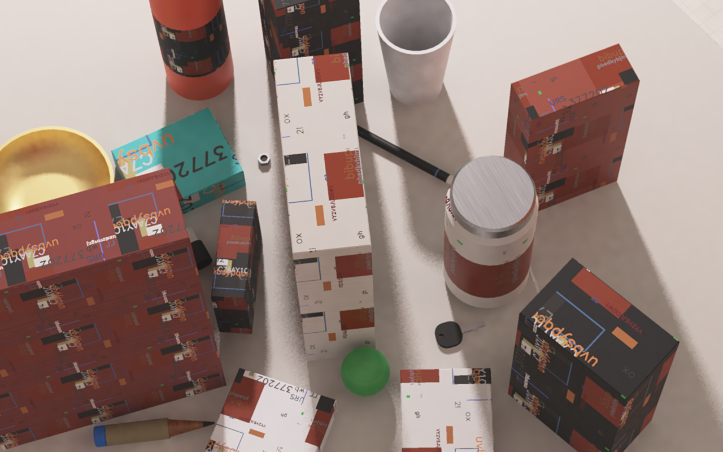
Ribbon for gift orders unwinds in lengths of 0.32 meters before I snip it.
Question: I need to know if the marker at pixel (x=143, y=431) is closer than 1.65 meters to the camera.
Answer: Yes

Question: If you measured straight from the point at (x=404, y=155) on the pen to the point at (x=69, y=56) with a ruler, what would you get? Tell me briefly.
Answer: Around 0.32 meters, point to point.

